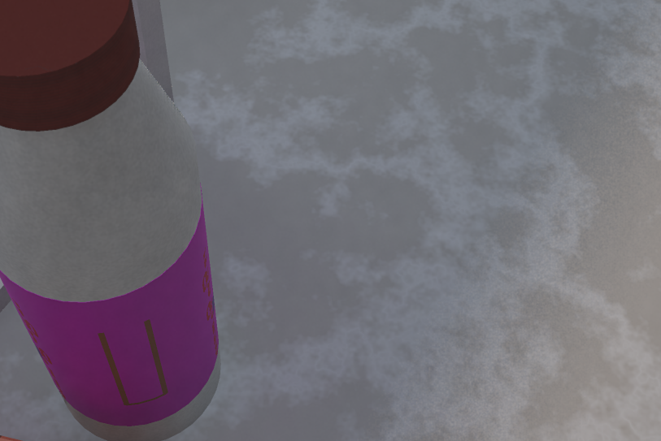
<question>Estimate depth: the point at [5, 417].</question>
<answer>around 249mm</answer>
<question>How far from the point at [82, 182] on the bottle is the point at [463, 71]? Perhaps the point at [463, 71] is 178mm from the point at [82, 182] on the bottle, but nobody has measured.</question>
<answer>around 193mm</answer>
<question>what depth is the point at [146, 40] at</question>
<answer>around 267mm</answer>
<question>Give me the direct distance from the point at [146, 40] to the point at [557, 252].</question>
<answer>around 135mm</answer>
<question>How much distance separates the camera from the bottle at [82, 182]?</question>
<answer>around 154mm</answer>
